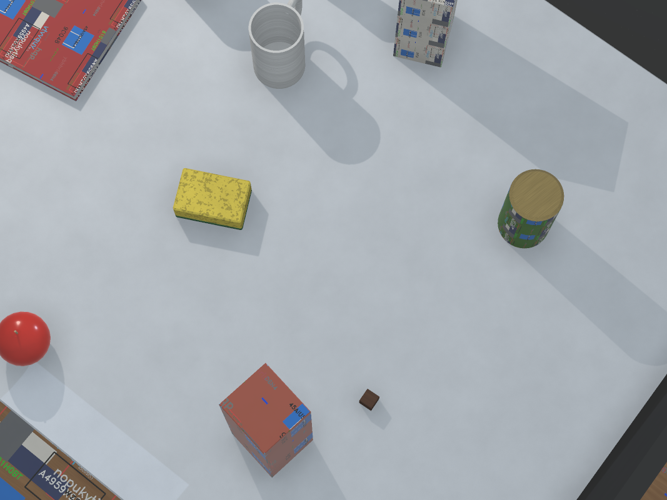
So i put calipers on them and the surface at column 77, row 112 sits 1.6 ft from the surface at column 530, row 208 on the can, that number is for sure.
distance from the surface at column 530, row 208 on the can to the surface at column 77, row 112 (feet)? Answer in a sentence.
Measured in 3D, the distance from the surface at column 530, row 208 on the can to the surface at column 77, row 112 is 1.6 ft.
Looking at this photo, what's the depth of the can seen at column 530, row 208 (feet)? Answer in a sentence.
The can seen at column 530, row 208 has a depth from the camera of 4.2 ft.
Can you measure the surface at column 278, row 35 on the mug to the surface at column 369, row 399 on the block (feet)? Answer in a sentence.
The distance from the surface at column 278, row 35 on the mug to the surface at column 369, row 399 on the block is 1.3 ft.
